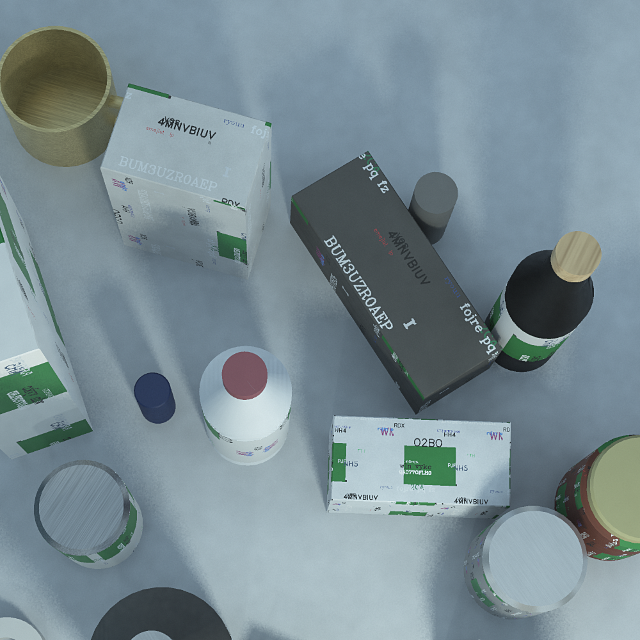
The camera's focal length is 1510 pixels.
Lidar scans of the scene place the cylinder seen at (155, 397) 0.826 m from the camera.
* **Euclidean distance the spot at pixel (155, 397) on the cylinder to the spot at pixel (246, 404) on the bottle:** 0.092 m.
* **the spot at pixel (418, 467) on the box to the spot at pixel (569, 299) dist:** 0.126 m.
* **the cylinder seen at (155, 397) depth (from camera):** 0.826 m.
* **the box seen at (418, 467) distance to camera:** 0.813 m.
